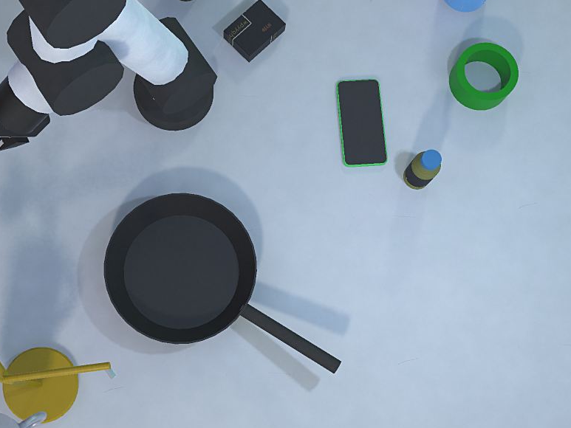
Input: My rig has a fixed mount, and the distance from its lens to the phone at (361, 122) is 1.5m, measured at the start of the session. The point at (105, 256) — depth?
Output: Approx. 1.37m
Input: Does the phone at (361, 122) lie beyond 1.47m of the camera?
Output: Yes
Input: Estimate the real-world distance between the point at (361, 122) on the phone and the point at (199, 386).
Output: Approx. 0.53m
